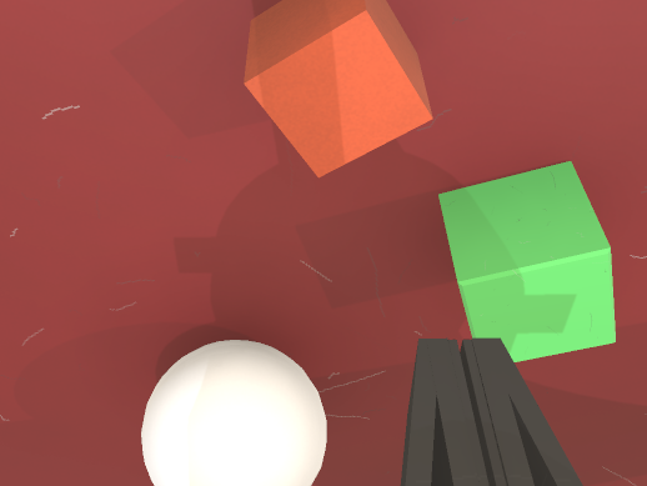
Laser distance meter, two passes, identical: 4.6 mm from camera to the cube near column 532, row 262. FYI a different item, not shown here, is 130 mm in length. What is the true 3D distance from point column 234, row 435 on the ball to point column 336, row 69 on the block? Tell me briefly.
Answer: About 105 mm, straight-line.
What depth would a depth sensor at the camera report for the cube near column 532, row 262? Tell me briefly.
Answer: About 169 mm, going by the photo. Is 4.6 mm a typo?
